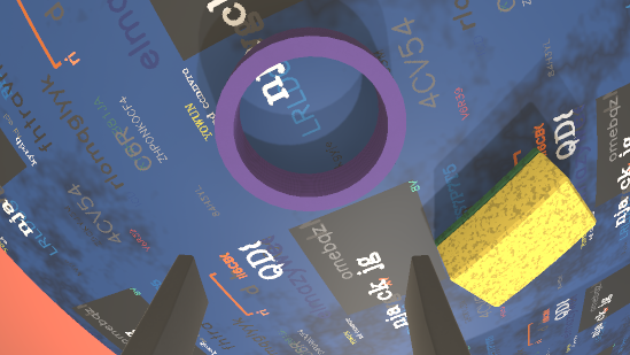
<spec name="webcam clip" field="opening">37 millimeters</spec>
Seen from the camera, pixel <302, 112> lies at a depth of 203 millimeters.
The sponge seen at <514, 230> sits 206 millimeters from the camera.
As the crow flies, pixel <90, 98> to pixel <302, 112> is 124 millimeters.
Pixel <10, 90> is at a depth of 181 millimeters.
